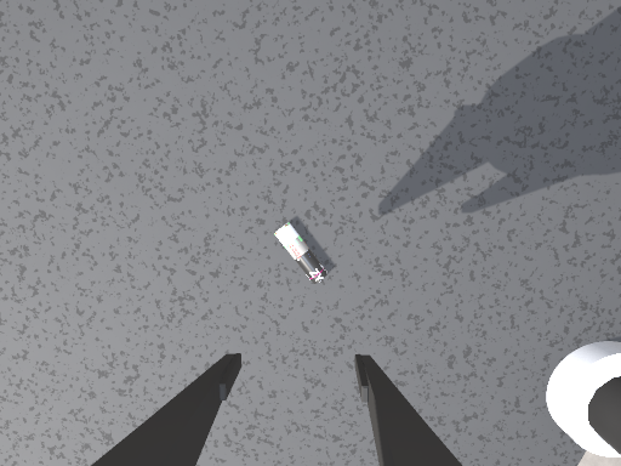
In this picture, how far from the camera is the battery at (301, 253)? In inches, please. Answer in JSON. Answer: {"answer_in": 8.6}
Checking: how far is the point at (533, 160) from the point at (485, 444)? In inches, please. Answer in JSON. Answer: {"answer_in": 9.5}
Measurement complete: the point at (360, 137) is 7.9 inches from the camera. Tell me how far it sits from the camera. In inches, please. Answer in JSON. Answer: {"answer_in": 7.9}
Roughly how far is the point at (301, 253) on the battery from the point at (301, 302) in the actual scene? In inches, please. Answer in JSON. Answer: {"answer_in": 1.7}
